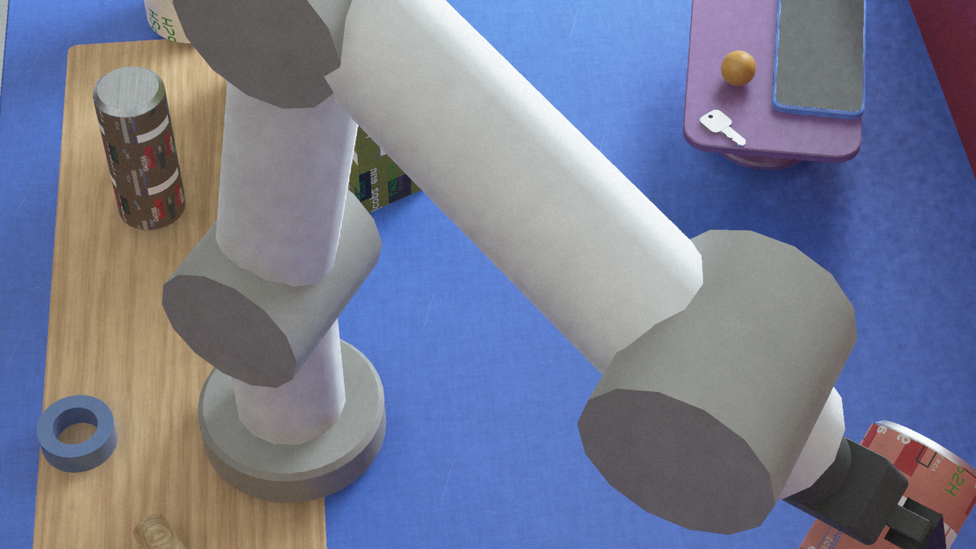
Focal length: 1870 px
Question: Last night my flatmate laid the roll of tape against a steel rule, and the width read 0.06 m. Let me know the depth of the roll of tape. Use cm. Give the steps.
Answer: True span ≈ 6.0 cm (your figure)
Edges: (40, 445), (114, 422)
Span in pixels = sqrt((114 - 40)^2 + (445 - 422)^2) = 77 px
Distance from the camera = focal length * true span / span in pixels = 1870 * 6.0 / 77 = 145.7 cm
